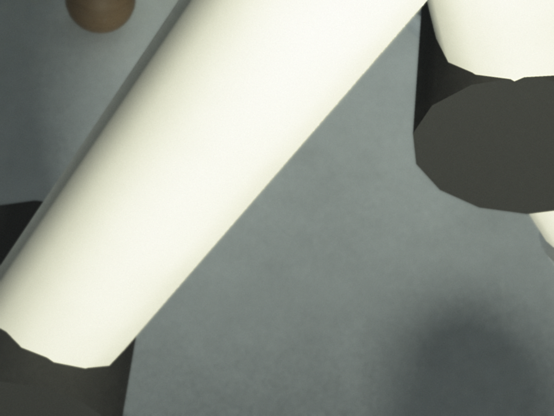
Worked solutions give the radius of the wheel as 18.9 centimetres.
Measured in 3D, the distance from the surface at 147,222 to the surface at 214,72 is 7.4 centimetres.
